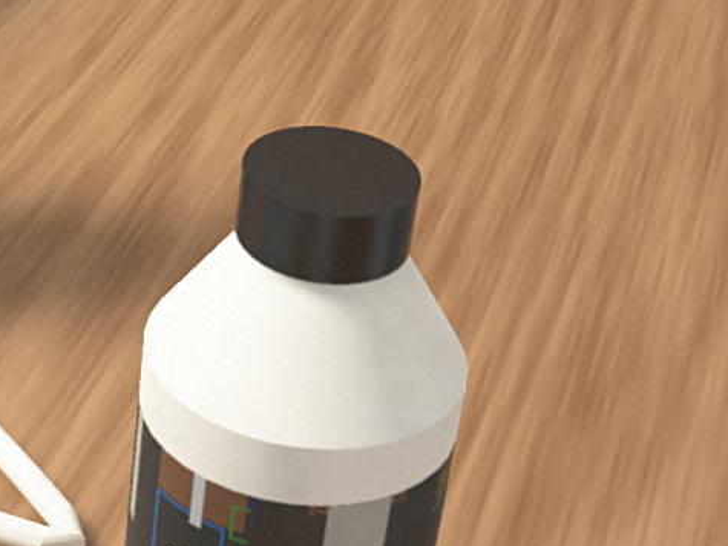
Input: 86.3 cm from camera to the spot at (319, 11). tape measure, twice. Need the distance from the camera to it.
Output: 86.3 cm
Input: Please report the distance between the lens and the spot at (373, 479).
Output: Approximately 45.2 cm
